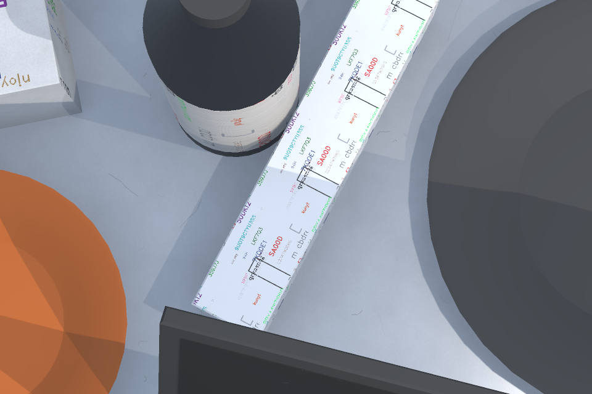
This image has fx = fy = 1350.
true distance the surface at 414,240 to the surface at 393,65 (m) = 0.1
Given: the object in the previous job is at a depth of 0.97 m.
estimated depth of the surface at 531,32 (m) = 0.72
